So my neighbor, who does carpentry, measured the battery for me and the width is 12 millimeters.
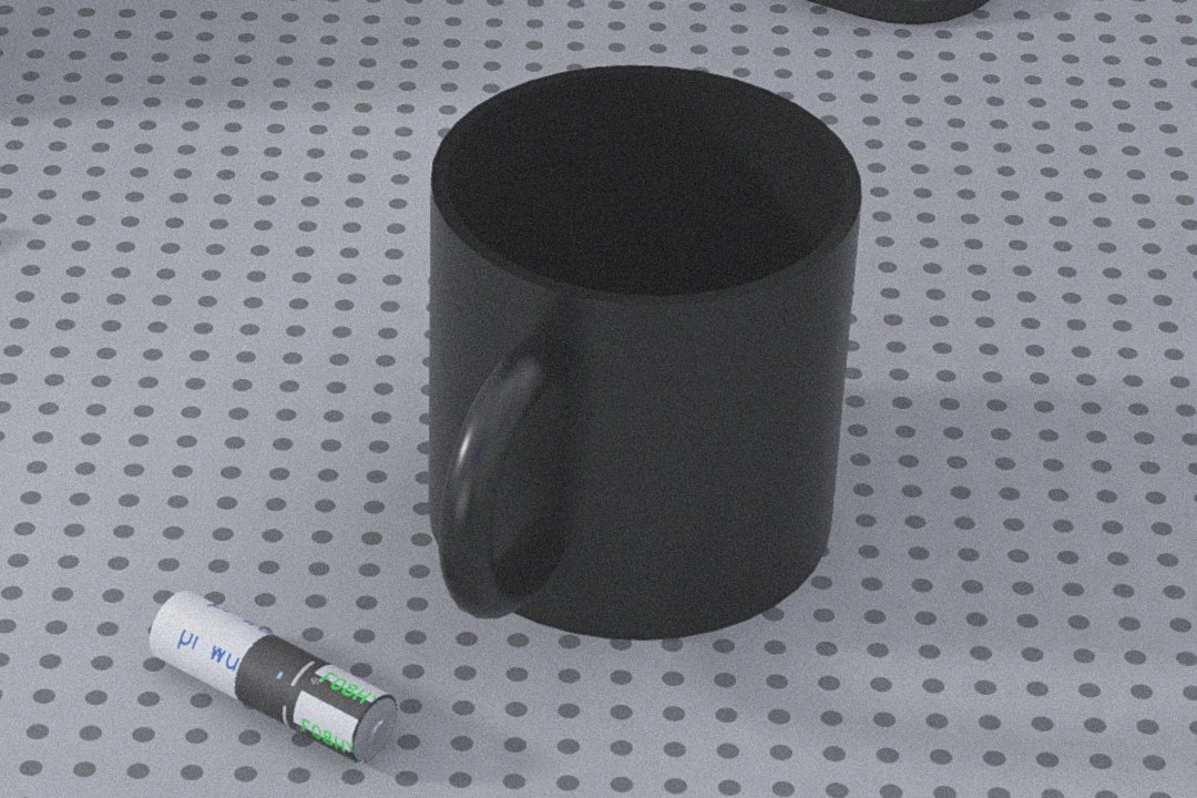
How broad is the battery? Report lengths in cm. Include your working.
Real size = 1.2 cm (given)
There's nothing to calculate: the width is 1.2 cm.
